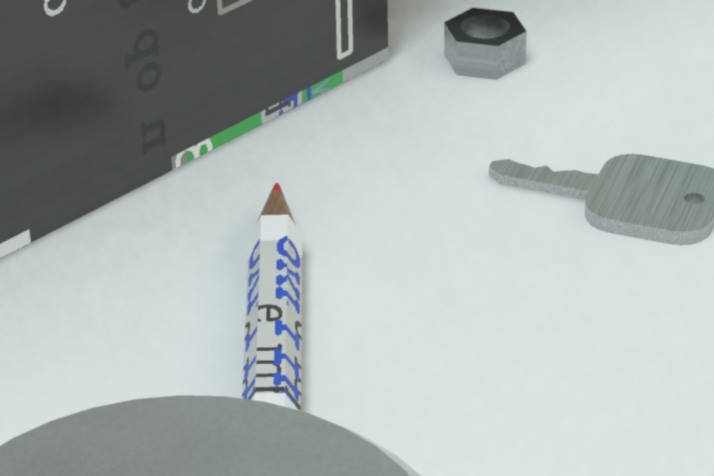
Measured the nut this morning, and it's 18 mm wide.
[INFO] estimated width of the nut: 18 mm
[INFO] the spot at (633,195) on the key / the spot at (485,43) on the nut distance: 60 mm
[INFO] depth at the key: 435 mm
